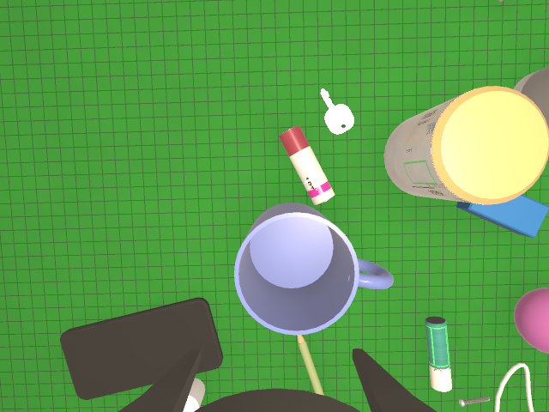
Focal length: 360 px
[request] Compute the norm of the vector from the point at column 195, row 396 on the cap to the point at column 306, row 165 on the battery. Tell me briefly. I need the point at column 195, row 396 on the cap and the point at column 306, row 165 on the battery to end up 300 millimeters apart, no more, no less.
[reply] roughly 232 millimeters
